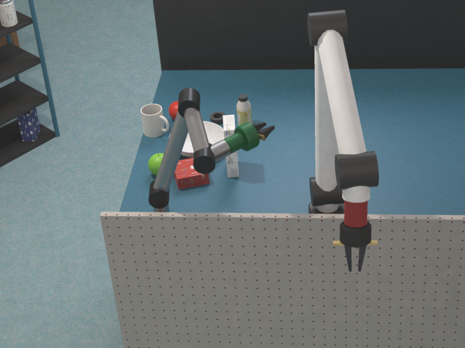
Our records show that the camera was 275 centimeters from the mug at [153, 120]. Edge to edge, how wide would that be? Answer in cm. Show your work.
Depth ≈ 275.0 cm (your figure)
Edges: (142, 122), (165, 118)
Size in the image = √((165 - 142)² + (122 - 118)²) = 23 px
Focal length ≈ 1050 px
Real size = depth · size in the image / focal length = 275.0 · 23 / 1050 = 6.0 cm
